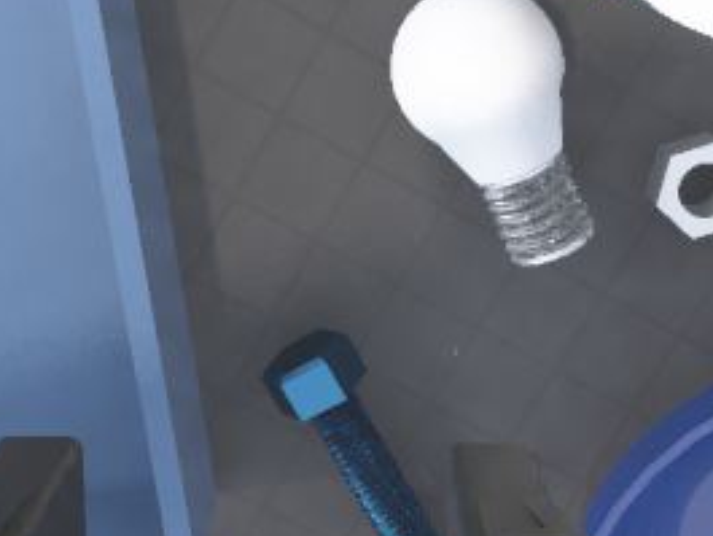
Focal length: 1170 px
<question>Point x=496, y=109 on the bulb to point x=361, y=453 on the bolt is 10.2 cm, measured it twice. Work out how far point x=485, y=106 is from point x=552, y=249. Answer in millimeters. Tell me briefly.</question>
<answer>The Euclidean distance from point x=485, y=106 to point x=552, y=249 measures 43 mm.</answer>
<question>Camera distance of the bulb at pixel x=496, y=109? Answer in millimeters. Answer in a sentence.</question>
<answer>The camera sees the bulb at pixel x=496, y=109 at a depth of 259 mm.</answer>
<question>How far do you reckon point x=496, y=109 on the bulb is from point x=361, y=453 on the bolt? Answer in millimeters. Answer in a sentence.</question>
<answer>Measured point to point, point x=496, y=109 on the bulb and point x=361, y=453 on the bolt are 102 mm apart.</answer>
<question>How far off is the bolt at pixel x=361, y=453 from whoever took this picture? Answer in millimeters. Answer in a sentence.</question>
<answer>The distance from the camera to the bolt at pixel x=361, y=453 is 310 mm.</answer>
